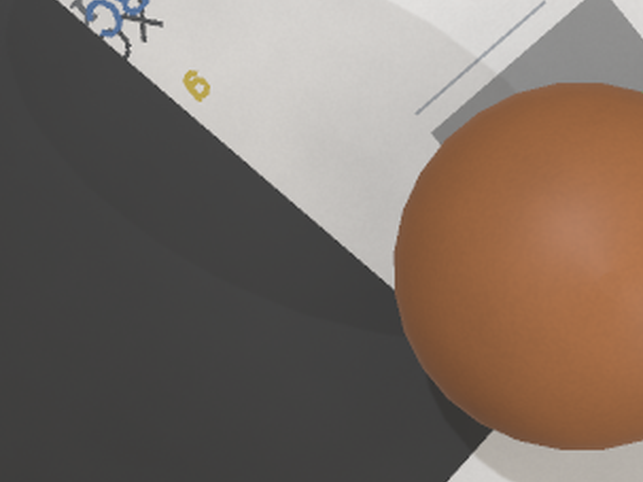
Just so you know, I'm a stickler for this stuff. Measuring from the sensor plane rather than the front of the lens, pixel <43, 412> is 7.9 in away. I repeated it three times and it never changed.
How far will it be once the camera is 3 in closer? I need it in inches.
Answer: 4.9 in
